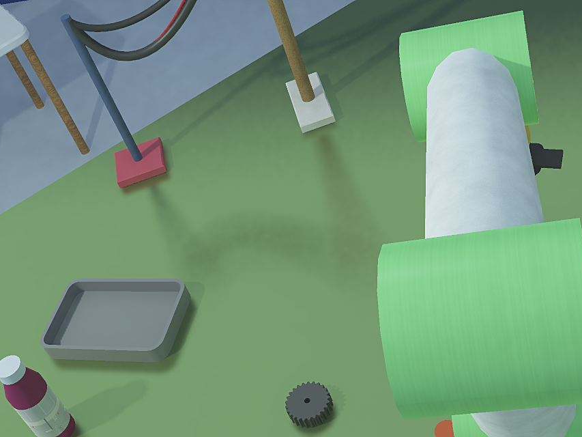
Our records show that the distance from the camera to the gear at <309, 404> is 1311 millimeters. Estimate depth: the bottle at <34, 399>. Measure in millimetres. about 1343 millimeters
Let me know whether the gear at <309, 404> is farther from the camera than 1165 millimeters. yes
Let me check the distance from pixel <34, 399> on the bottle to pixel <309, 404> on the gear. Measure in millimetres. about 371 millimeters
